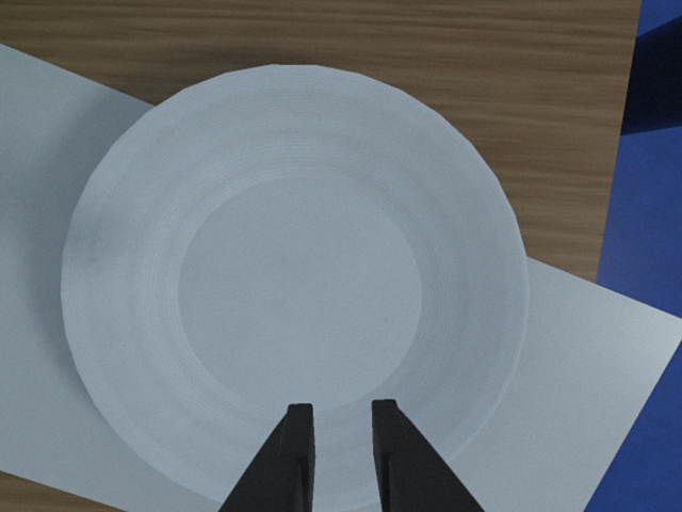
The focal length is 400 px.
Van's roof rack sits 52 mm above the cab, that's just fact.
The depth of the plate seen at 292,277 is 216 mm.
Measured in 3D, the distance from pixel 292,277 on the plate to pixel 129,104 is 120 mm.
